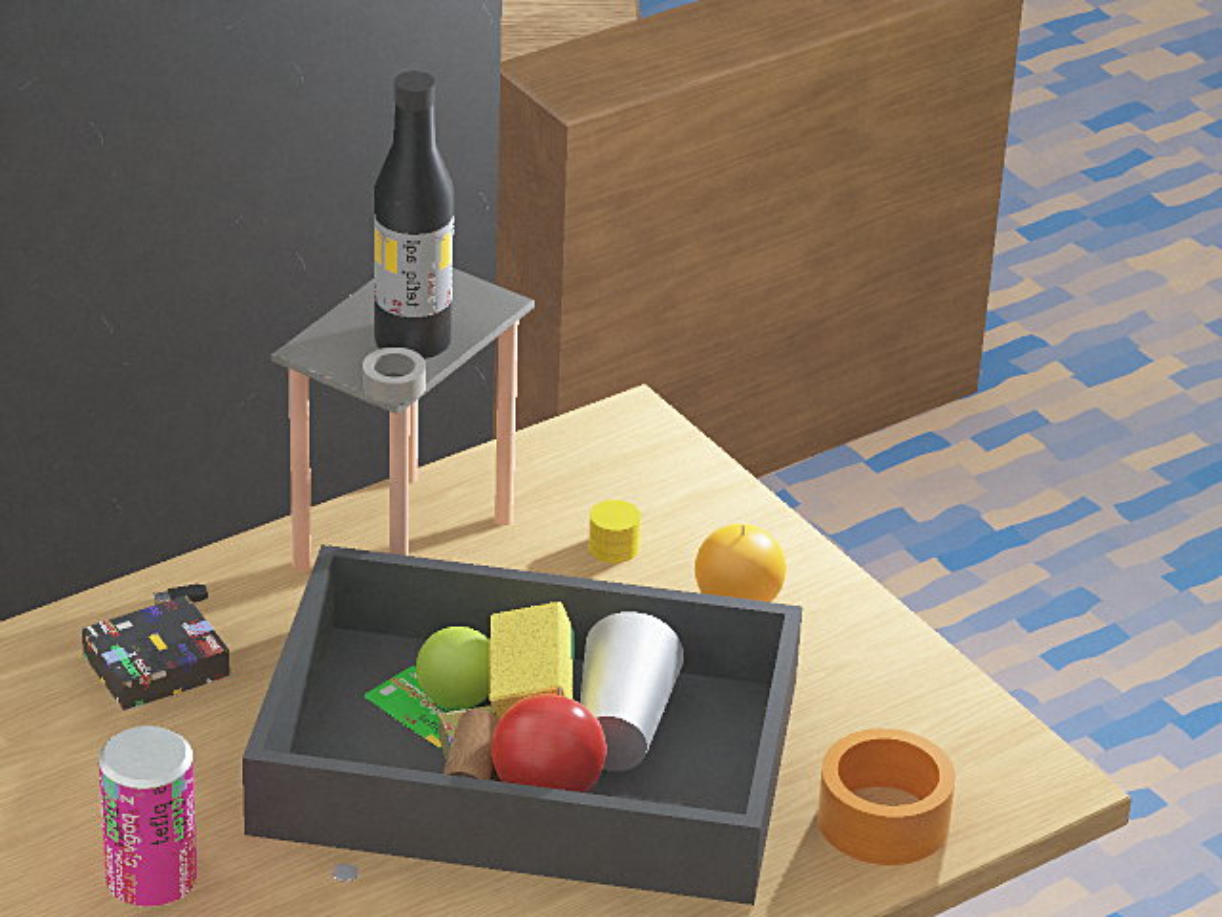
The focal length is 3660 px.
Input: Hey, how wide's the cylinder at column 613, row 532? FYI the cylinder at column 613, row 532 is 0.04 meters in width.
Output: 0.04 meters.
